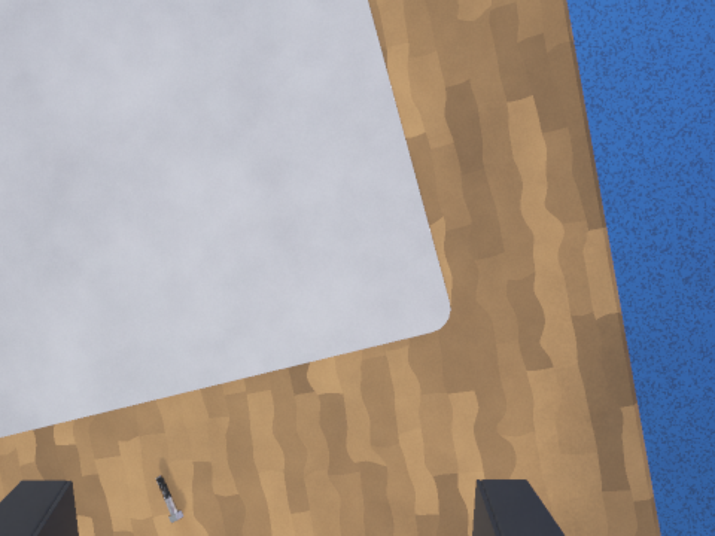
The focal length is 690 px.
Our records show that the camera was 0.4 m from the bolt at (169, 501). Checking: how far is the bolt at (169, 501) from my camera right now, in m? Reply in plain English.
It's 0.4 m away.
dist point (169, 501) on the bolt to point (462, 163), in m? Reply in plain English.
I get 0.257 m.
